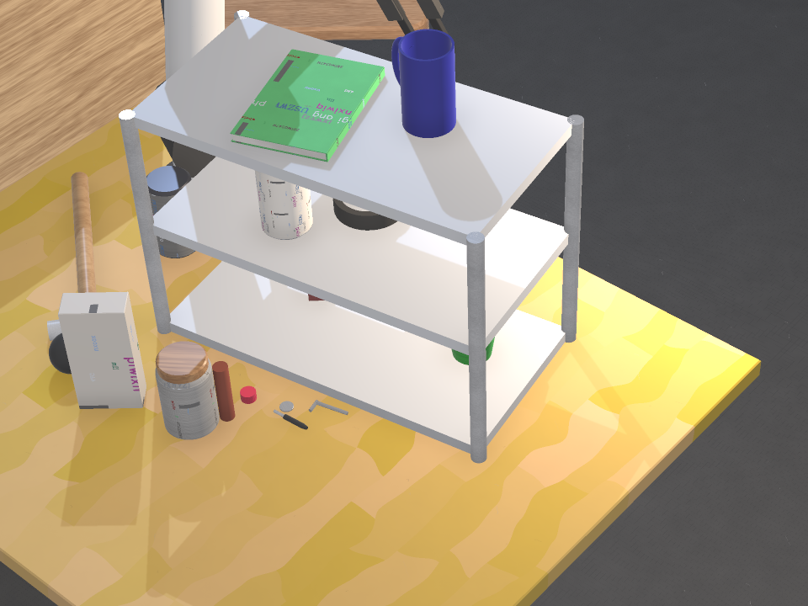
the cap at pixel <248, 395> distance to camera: 2.33 m
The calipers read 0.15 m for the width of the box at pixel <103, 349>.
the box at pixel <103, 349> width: 0.15 m
